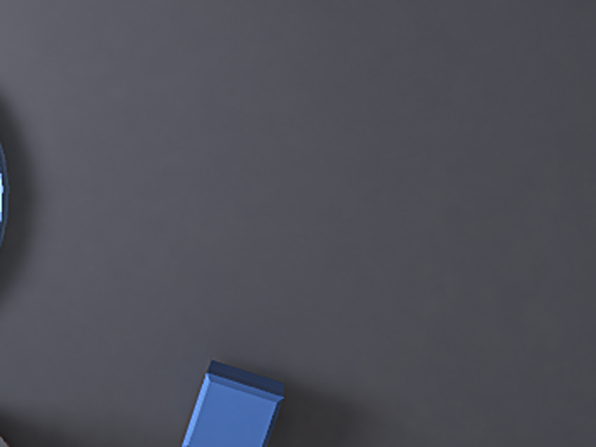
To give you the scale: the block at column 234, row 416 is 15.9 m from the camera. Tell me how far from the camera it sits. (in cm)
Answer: It looks closer to 15.9 cm, so I'd double-check that 15.9 m.
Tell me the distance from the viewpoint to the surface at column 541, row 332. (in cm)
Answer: 17.3 cm
